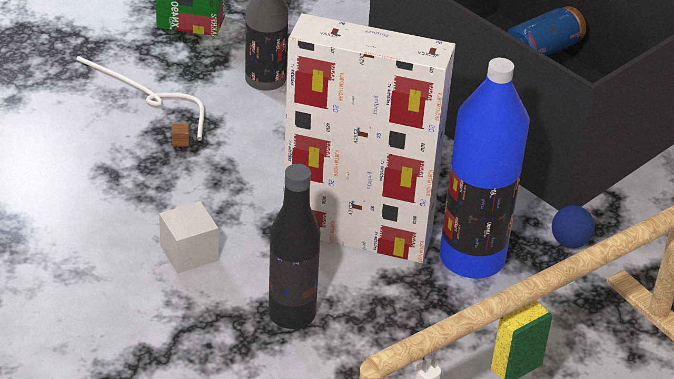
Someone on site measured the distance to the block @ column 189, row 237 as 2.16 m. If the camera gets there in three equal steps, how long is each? 0.72 m
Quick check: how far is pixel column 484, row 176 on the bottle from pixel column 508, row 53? 0.27 m
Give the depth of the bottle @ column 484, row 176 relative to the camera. 2.09 m
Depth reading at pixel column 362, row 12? 2.75 m
